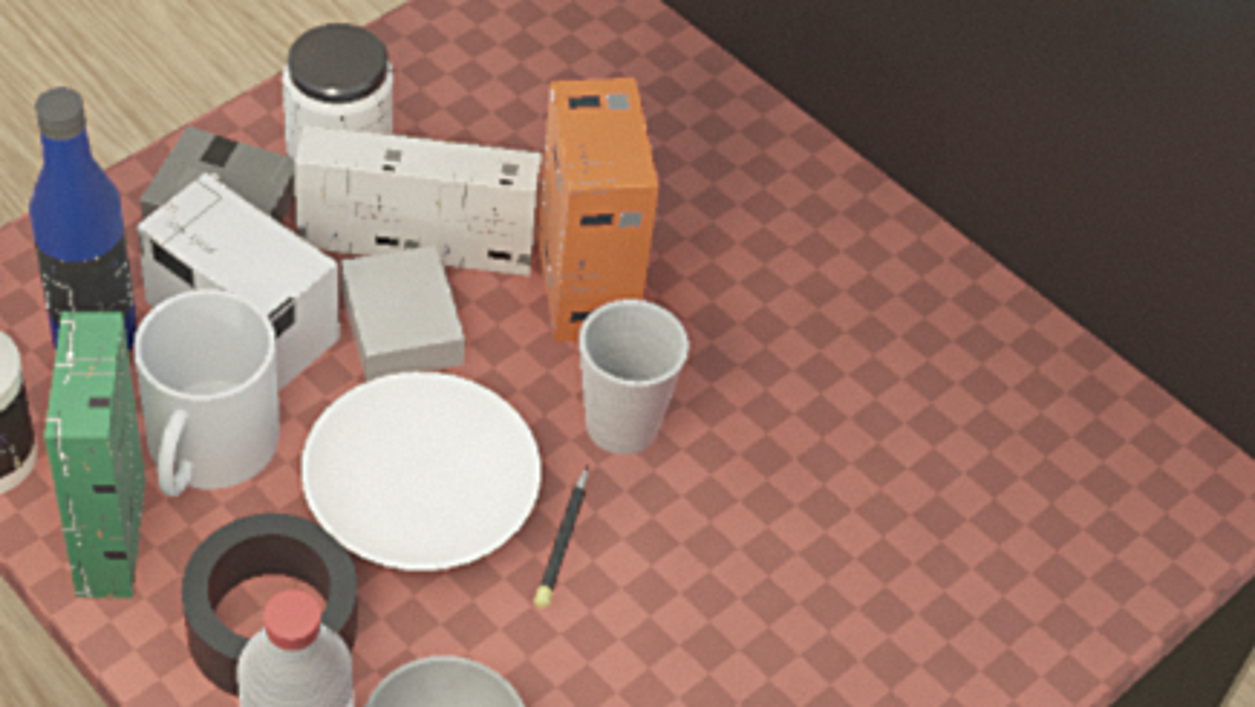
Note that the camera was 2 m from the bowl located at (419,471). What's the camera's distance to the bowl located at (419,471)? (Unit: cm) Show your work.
Distance ≈ 200.0 cm (your figure)
There's nothing to calculate: the depth is 200.0 cm.
